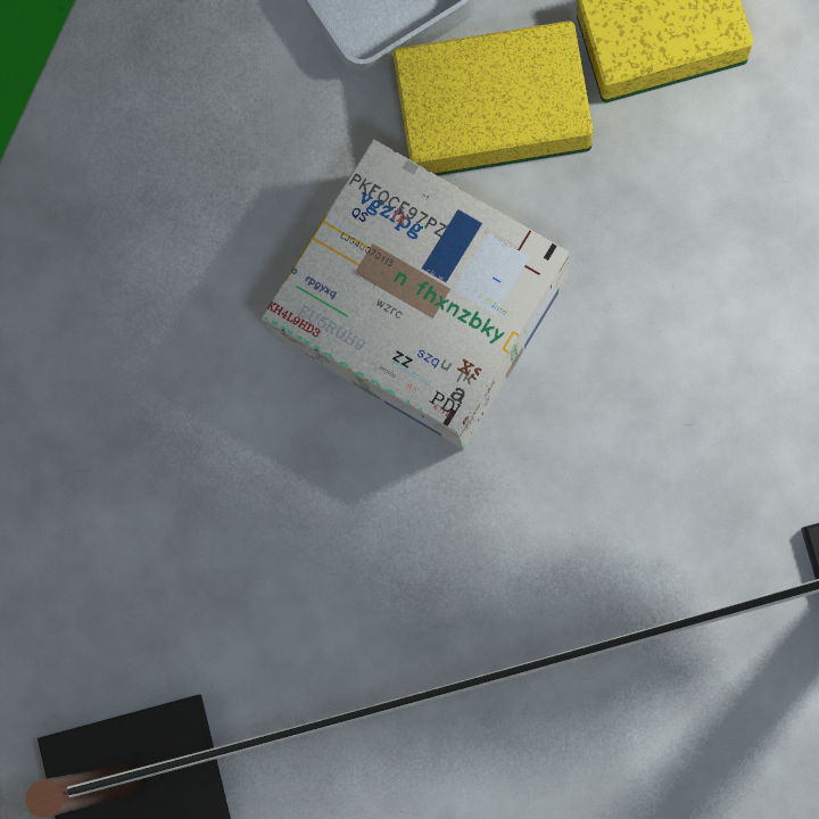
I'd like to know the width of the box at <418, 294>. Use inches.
5.6
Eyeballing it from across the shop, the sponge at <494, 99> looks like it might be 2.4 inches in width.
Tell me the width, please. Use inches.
4.4
